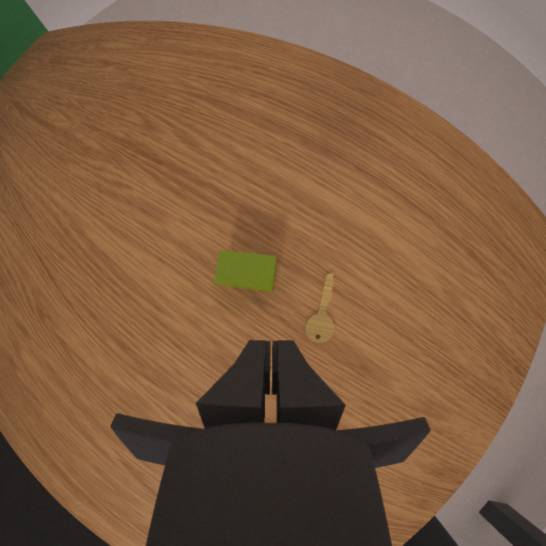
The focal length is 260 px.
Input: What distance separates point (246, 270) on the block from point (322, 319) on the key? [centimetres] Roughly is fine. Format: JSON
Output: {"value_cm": 7}
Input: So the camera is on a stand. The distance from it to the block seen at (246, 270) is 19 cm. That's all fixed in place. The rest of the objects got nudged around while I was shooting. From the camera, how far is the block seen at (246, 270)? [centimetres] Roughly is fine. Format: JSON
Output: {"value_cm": 19}
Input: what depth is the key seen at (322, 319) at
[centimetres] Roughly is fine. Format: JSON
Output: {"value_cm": 21}
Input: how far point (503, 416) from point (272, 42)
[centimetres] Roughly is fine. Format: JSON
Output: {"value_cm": 58}
